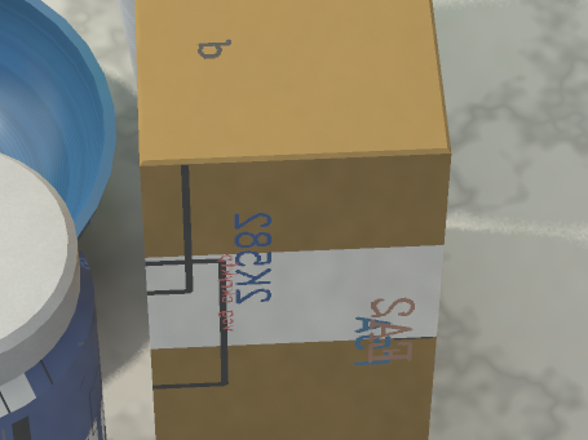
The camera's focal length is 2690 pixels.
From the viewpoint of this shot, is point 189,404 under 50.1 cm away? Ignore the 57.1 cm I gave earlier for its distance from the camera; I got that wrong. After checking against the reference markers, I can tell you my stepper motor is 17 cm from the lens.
No
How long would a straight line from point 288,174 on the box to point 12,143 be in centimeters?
20.3
